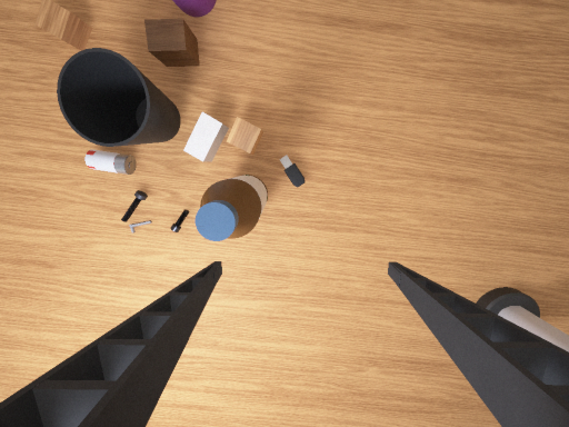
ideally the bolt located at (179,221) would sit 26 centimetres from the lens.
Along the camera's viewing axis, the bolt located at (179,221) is 34 centimetres out.
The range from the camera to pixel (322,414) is 42 centimetres.
